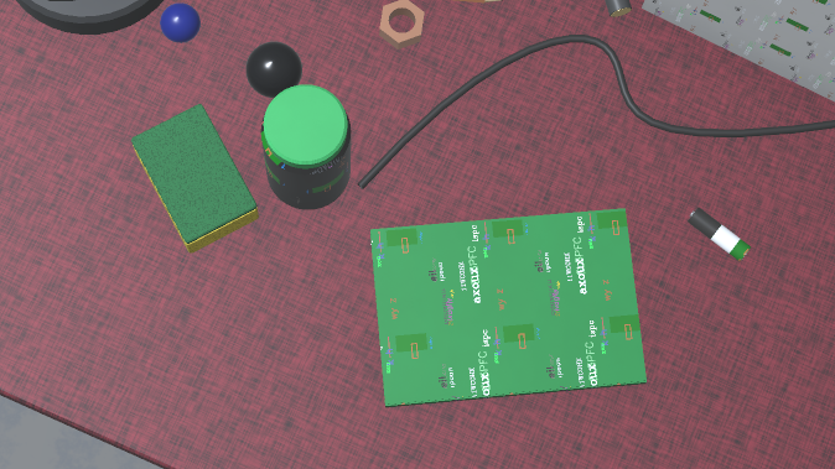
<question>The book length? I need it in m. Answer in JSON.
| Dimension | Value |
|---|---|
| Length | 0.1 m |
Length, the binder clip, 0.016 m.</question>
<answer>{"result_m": 0.1}</answer>
